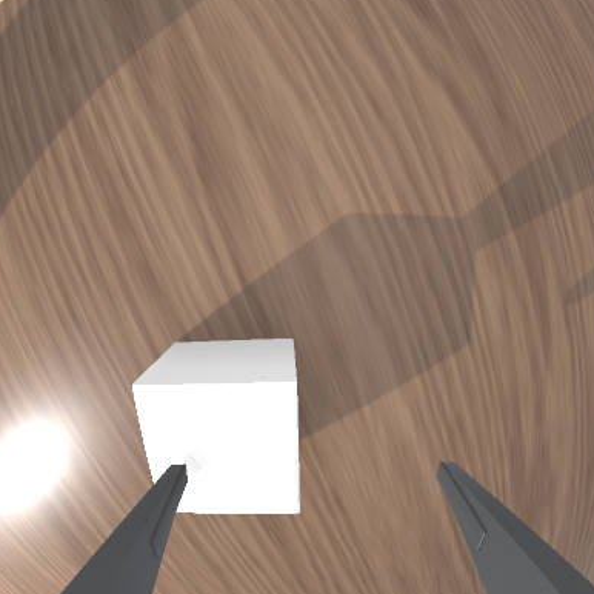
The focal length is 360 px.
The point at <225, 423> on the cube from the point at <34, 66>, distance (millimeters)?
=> Around 201 millimeters.
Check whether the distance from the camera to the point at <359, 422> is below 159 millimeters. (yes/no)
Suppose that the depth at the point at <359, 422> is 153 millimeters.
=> Yes.
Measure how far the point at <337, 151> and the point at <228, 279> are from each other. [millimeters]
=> Around 66 millimeters.
